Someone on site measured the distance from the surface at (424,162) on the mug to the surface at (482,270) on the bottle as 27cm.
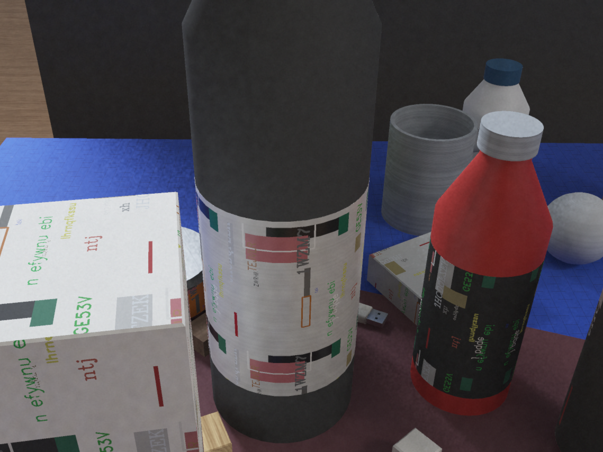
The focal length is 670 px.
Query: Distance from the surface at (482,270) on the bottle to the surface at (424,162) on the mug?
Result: 27cm
